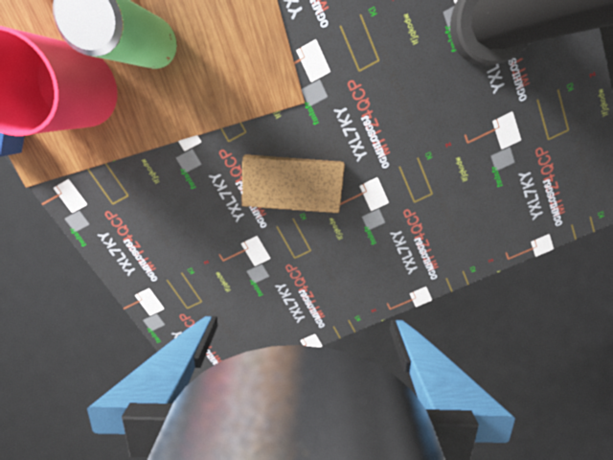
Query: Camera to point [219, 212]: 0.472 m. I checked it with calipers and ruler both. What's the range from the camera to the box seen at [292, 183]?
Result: 0.438 m
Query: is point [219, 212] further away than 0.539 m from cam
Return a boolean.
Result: False
